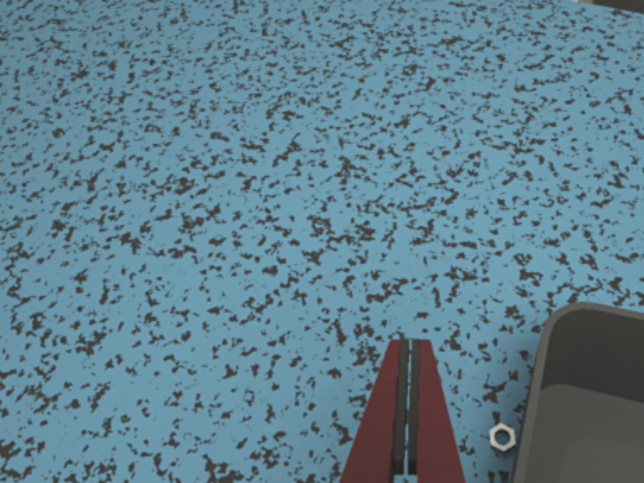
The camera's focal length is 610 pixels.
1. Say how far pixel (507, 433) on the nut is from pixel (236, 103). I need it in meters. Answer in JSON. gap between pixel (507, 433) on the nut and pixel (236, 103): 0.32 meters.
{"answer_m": 0.32}
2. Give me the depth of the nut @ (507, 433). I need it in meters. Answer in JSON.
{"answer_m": 0.295}
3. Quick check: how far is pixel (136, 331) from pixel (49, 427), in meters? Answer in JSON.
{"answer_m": 0.064}
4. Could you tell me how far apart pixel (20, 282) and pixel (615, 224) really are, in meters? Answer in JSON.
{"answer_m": 0.373}
